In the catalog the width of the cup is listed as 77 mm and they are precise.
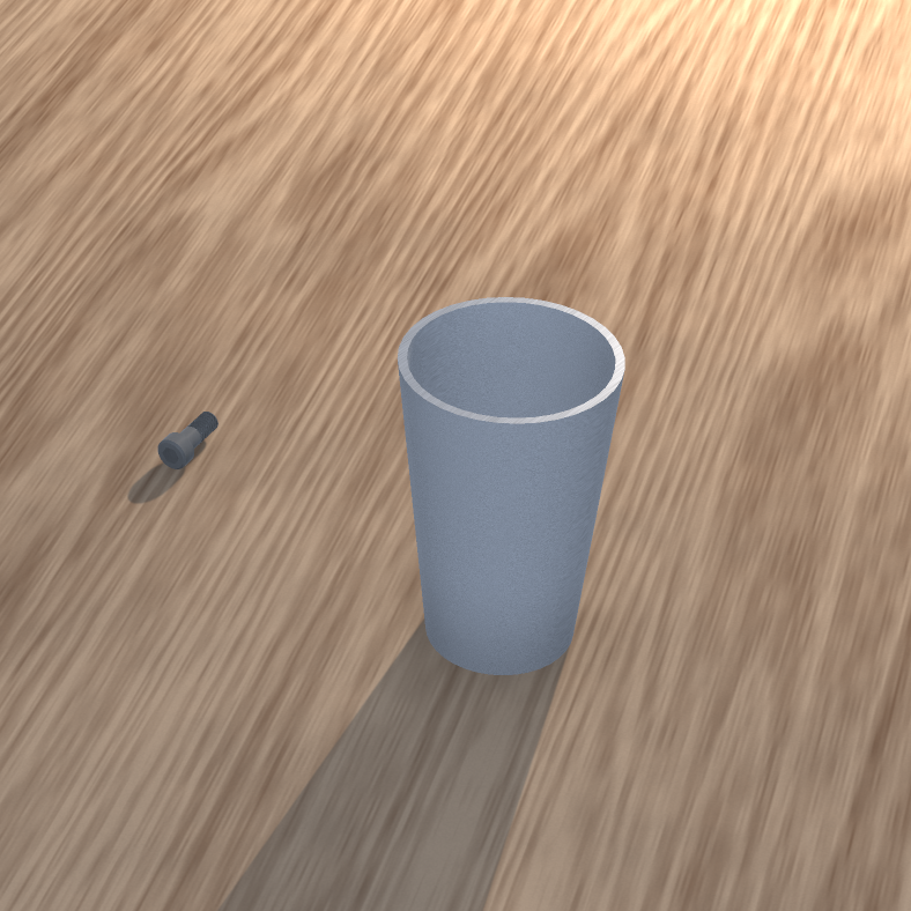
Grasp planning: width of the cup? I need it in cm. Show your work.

Physical size ≈ 7.7 cm (from the question)
Answer: 7.7 cm
